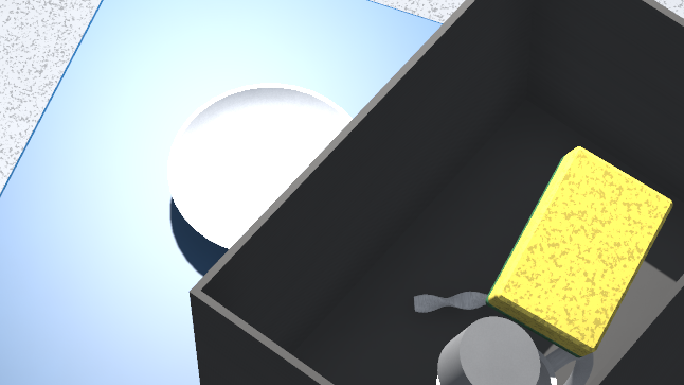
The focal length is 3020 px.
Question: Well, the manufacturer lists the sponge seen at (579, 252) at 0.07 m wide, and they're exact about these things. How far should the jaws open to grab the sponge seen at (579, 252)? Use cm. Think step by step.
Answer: Actual size = 7.0 cm (given)
No estimate is needed, so the answer is 7.0 cm.
